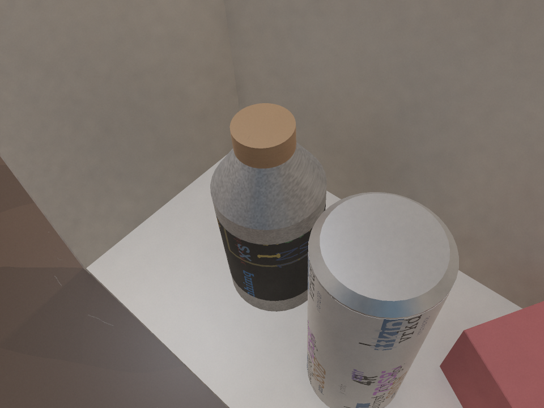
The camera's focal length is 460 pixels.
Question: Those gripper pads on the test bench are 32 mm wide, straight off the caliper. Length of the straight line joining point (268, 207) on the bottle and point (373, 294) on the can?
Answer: 81 mm

